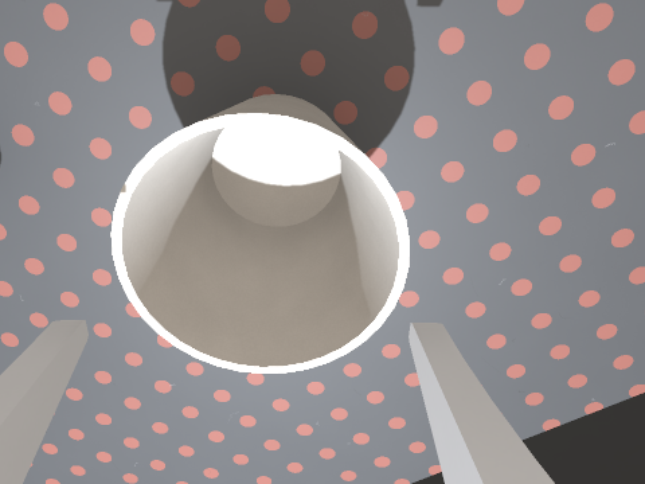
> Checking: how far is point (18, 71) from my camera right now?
Somewhere near 19.6 cm.
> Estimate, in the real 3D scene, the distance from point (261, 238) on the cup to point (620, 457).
Roughly 135.6 cm.
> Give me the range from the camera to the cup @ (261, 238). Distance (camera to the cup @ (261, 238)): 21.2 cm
That's 21.2 cm.
